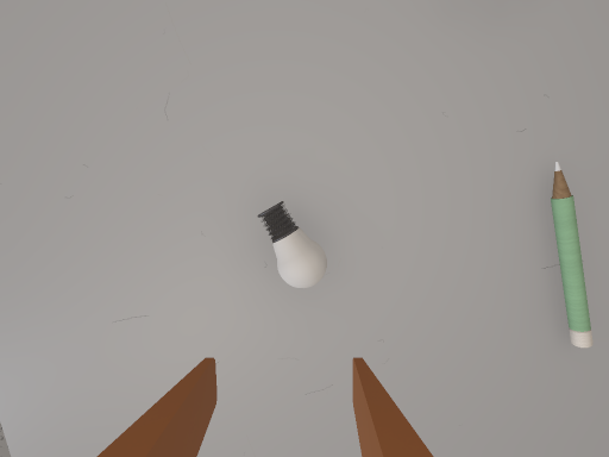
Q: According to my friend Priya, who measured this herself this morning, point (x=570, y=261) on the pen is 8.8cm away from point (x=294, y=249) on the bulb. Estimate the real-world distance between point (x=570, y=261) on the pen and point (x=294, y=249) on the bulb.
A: 8.8cm.
